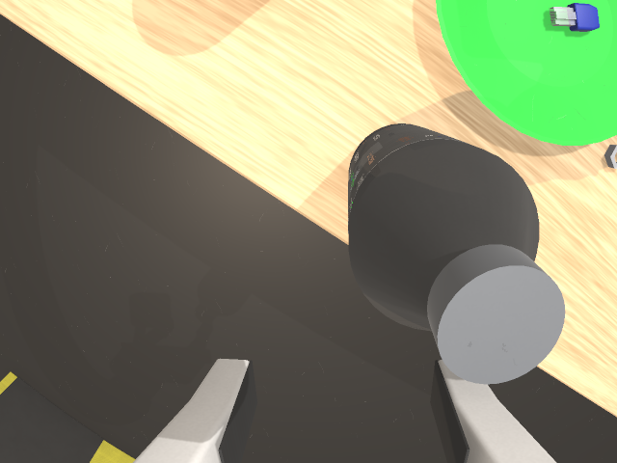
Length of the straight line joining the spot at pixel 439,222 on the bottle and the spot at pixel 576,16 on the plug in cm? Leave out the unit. 20.6
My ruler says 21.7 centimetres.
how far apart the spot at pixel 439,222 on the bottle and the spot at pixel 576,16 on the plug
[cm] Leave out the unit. 21.7
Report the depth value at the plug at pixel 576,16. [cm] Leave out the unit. 20.8
